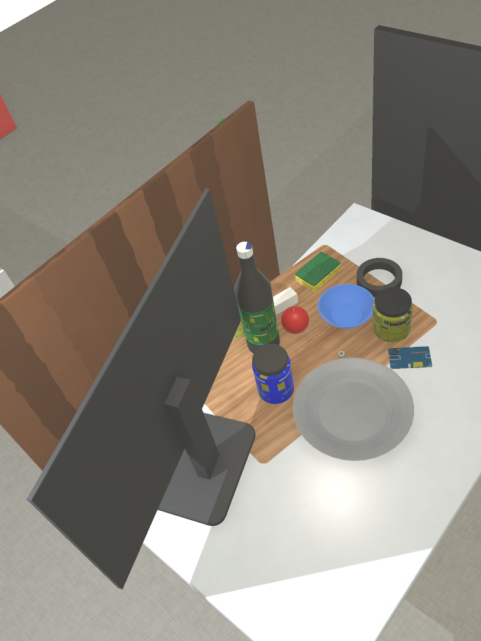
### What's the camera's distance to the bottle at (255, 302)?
122.8 cm

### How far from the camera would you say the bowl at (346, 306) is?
141.6 cm

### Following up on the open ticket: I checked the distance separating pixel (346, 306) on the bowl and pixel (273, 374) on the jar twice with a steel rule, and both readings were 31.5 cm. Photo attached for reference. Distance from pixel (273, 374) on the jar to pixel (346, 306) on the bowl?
31.5 cm

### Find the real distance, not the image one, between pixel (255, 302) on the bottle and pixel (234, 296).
4.4 cm

